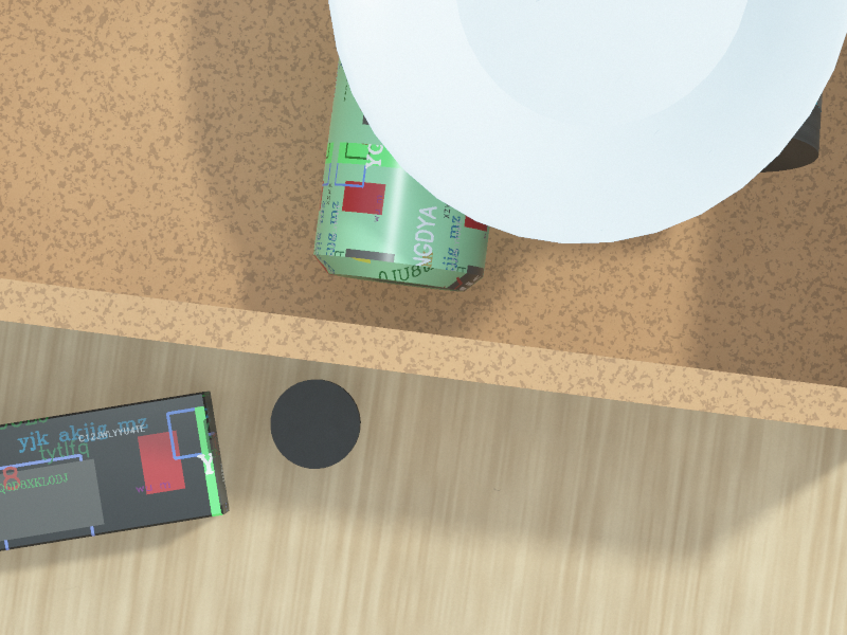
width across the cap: 0.033 meters
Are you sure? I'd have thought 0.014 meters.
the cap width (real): 0.033 meters
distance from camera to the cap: 1.121 meters
